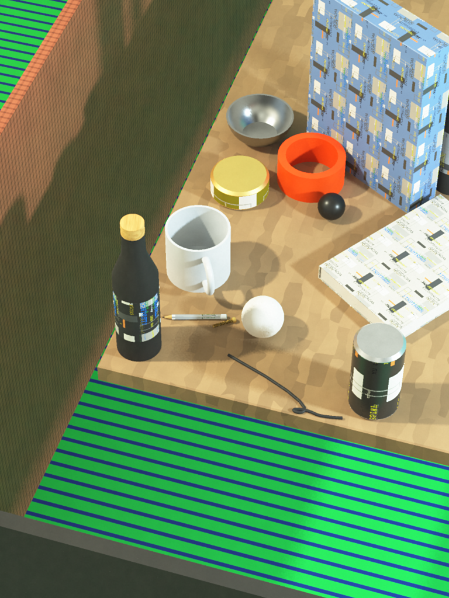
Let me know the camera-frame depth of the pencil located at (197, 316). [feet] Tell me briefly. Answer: About 7.3 feet.
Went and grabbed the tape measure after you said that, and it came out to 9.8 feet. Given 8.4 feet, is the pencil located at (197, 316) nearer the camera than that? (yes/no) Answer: No
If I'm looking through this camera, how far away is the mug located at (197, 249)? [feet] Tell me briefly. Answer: 10.2 feet.
